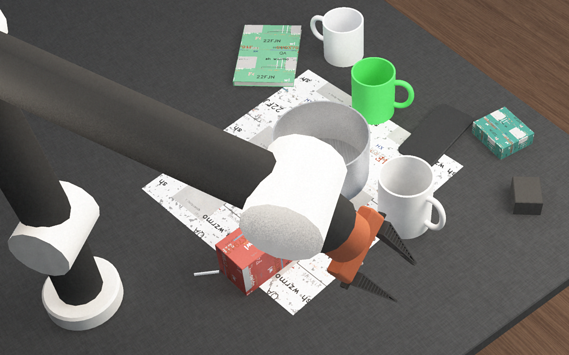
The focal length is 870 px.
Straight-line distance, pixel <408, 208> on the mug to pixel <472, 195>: 0.17 m.
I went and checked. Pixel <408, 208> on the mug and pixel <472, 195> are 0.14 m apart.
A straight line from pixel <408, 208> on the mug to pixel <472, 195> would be 0.14 m long.
